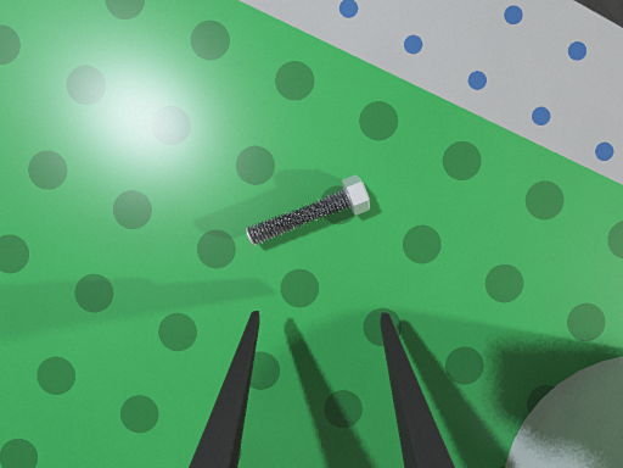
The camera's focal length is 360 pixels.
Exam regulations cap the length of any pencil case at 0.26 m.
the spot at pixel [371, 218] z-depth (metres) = 0.144
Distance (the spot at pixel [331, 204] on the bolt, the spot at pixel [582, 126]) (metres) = 0.106
